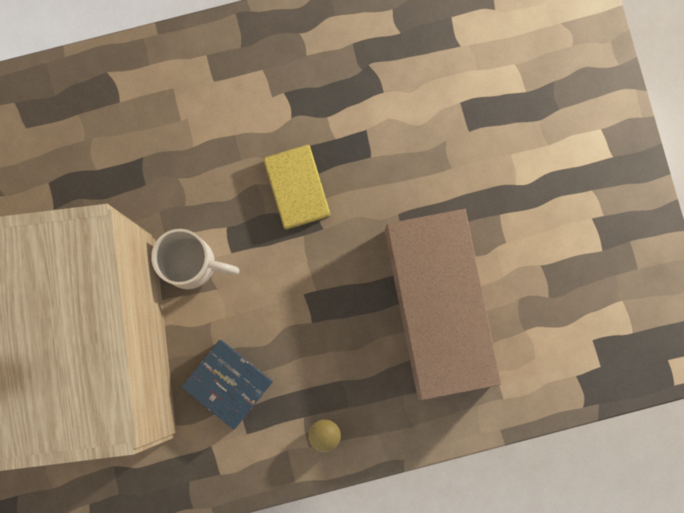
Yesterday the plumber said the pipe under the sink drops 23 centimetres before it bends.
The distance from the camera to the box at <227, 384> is 152 centimetres.
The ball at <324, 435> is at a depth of 150 centimetres.
